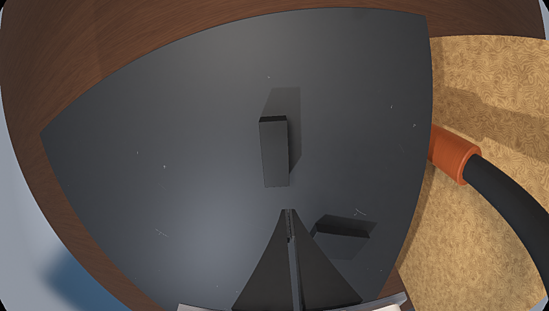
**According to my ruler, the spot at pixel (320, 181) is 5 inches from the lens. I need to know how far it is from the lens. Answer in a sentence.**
The scene depth at the spot at pixel (320, 181) is 5 inches.

